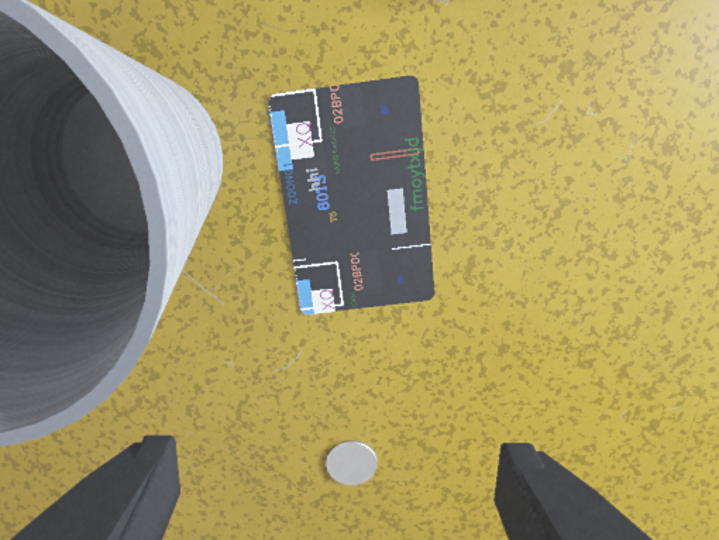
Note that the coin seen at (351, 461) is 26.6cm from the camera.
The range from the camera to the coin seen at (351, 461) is 26.6cm.
